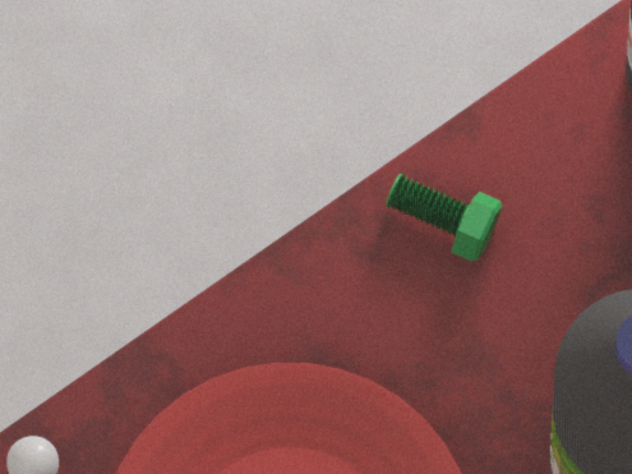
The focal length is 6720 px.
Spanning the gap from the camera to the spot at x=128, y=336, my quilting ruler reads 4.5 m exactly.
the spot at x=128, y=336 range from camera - 4.5 m
